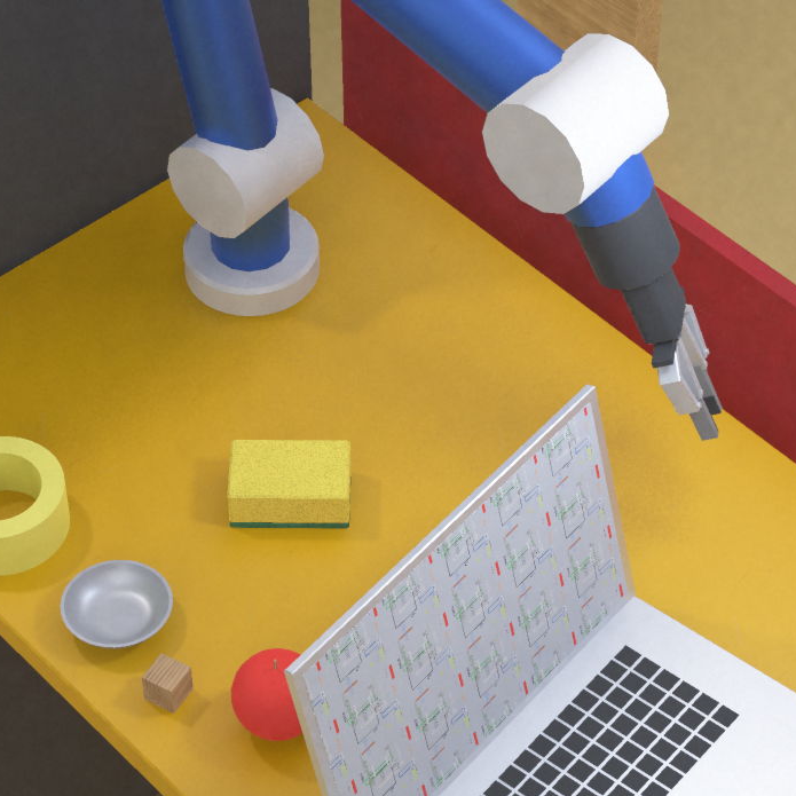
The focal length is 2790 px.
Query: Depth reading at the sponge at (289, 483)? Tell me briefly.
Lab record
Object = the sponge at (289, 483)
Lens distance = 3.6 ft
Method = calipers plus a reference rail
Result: That's 3.6 ft.
